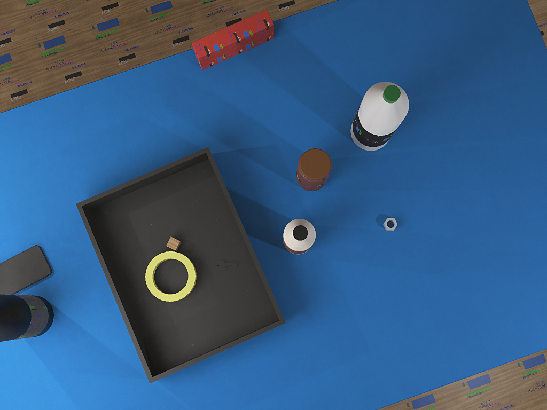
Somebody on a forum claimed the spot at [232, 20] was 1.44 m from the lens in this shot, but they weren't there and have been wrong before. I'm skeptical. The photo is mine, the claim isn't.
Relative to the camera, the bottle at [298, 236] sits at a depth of 1.52 m.
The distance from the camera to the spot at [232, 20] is 2.62 m.
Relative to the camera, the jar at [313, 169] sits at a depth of 1.54 m.
